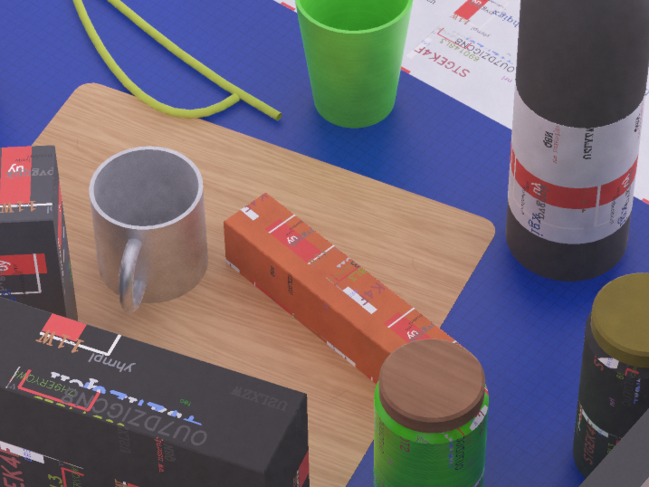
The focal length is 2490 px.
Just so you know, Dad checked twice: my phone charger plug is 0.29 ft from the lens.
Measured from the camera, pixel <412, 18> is 10.4 ft away.
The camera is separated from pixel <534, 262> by 5.7 ft.
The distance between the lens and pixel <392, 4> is 6 ft.
